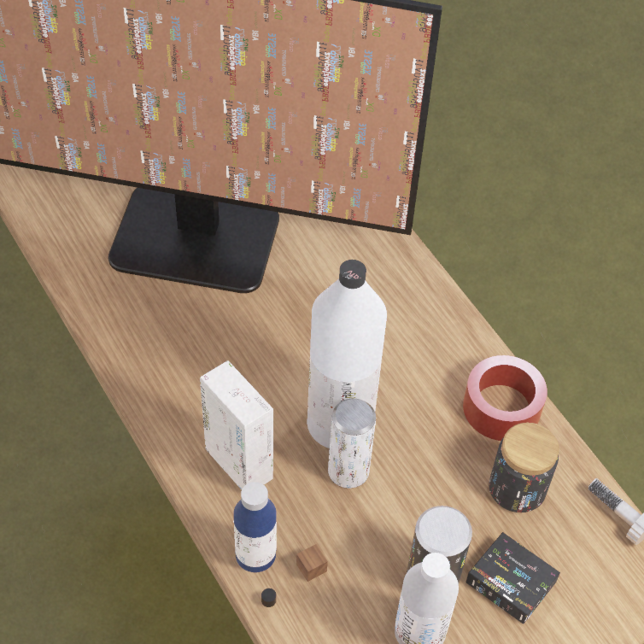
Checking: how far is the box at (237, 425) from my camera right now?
About 144cm.
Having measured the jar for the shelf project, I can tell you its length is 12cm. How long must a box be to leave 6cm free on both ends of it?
24cm.
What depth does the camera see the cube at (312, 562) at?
About 148cm.
